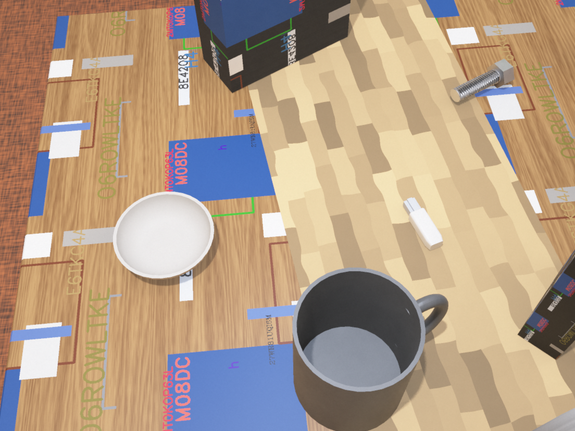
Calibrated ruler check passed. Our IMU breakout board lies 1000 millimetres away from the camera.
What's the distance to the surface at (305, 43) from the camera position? About 720 millimetres
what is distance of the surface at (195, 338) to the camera About 558 millimetres
